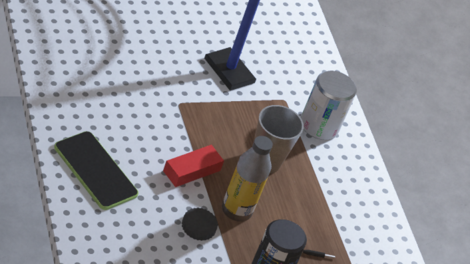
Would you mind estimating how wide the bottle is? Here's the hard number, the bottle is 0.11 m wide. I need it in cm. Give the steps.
Physical size ≈ 11.0 cm (your figure)
Answer: 11.0 cm
